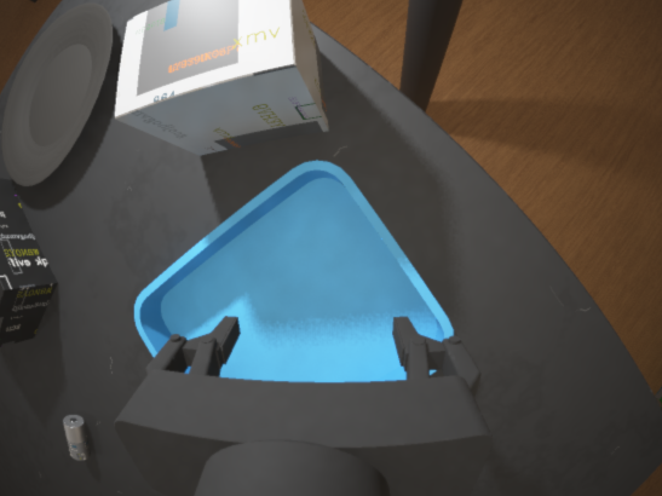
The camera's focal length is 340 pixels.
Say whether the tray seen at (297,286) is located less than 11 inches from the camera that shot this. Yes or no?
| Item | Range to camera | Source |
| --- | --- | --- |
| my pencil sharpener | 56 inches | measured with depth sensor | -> yes
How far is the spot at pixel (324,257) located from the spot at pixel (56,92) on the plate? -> From the spot at pixel (56,92) on the plate to the spot at pixel (324,257) it is 14.2 inches.
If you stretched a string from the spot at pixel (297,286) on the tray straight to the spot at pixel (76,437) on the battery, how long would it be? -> The 3D distance between the spot at pixel (297,286) on the tray and the spot at pixel (76,437) on the battery comes to 12.5 inches.
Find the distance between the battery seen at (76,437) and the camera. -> Measured from the camera, the battery seen at (76,437) is 10.1 inches away.
